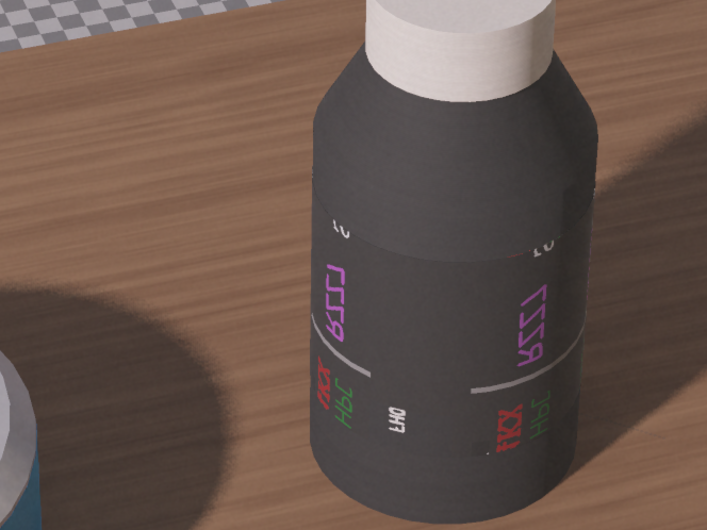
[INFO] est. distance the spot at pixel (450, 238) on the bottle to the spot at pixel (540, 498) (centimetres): 6
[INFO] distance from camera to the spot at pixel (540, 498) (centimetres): 62
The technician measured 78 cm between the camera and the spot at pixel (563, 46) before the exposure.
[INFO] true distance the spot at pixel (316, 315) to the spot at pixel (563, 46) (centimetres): 15
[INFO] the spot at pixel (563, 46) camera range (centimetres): 78
